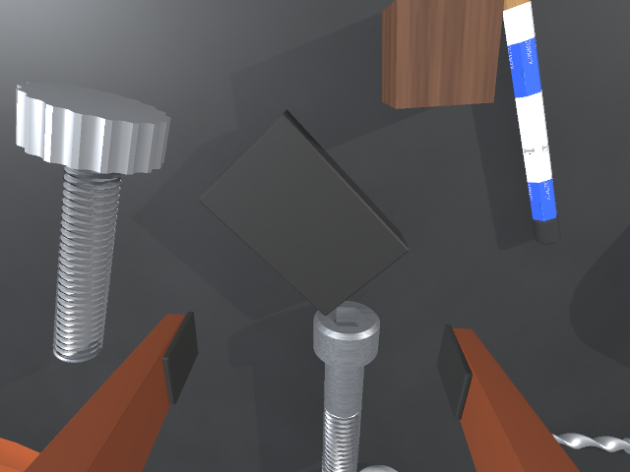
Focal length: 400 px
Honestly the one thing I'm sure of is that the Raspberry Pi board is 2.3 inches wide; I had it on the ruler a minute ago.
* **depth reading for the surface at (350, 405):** 7.7 inches
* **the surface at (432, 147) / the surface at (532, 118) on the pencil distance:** 1.5 inches
